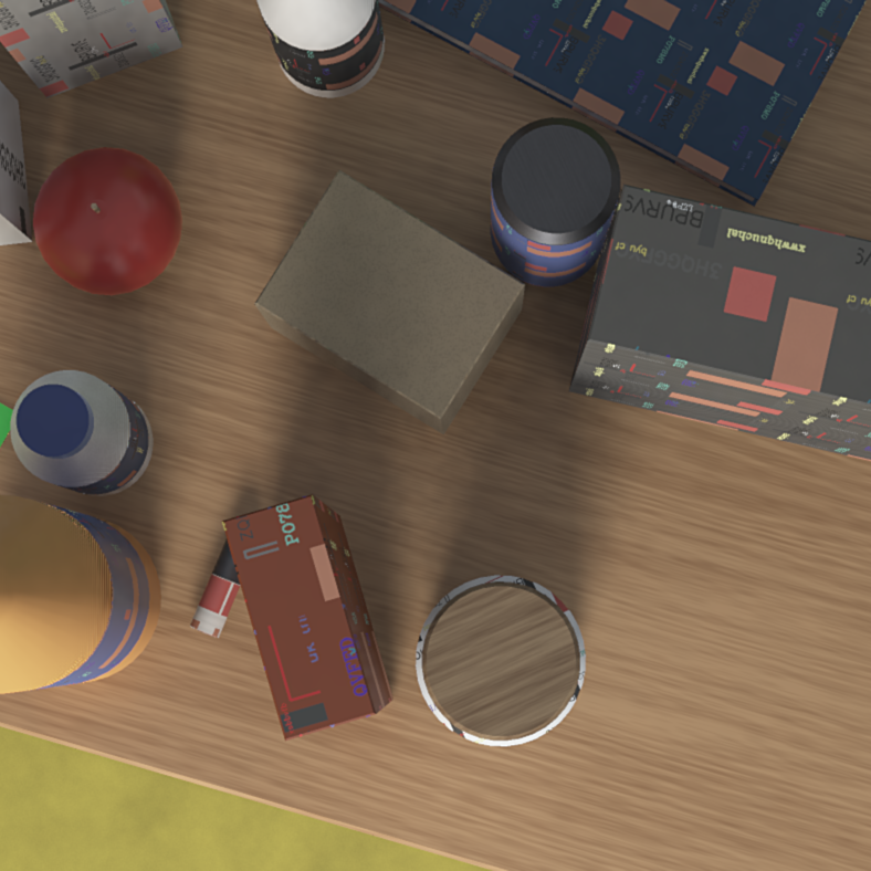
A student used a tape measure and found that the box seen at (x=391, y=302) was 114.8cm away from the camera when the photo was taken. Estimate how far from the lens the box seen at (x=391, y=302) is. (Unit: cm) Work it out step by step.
Distance = 114.8 cm (from the question)
No estimate is needed, so the answer is 114.8 cm.
